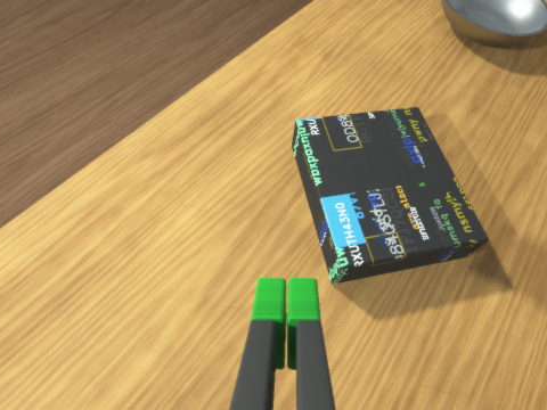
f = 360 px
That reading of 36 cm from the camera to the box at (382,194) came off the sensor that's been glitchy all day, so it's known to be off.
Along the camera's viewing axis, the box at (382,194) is 19.7 cm out.
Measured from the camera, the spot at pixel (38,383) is 16.8 cm away.
